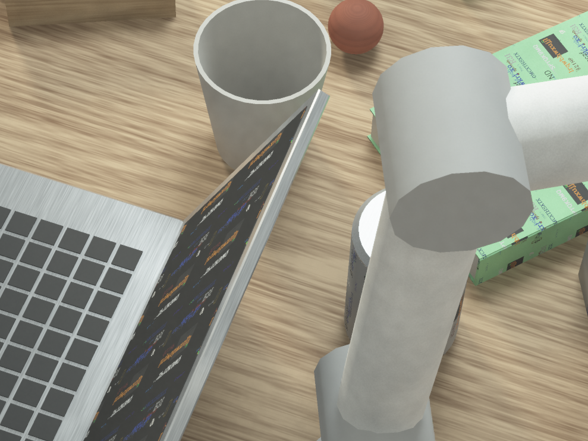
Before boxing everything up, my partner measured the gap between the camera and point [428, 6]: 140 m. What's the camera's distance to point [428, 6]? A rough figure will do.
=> I think there's been a mix-up: it looks like 136 cm, not 140 m.
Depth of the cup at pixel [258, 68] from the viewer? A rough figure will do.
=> About 127 cm.
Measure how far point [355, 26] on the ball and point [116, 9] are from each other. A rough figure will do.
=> About 17 cm.
